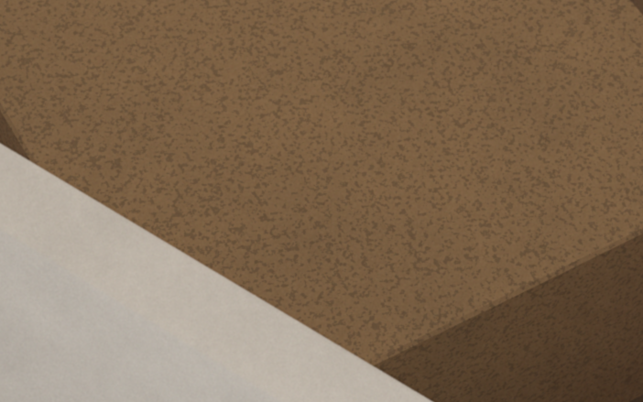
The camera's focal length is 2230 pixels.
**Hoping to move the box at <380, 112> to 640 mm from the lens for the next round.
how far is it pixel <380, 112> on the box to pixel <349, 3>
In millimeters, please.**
About 33 mm

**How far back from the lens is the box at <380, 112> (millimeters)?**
About 507 mm

